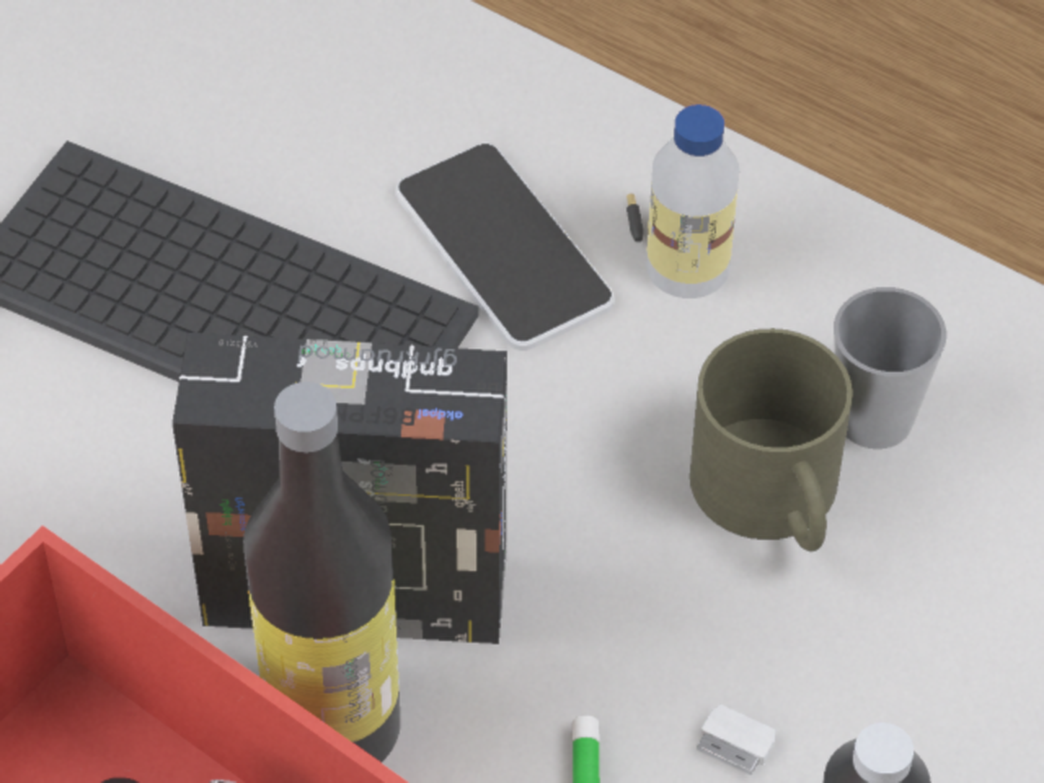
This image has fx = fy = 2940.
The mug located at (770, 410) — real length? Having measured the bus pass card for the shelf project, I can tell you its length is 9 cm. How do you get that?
Distance from the camera ≈ 172.8 cm
Edge pixels: (751, 536), (784, 330)
Apparent size = √((784 − 751)² + (536 − 330)²) = 209 px
True size = distance from the camera × apparent size ÷ focal length = 172.8 × 209 ÷ 2940 = 12.3 cm
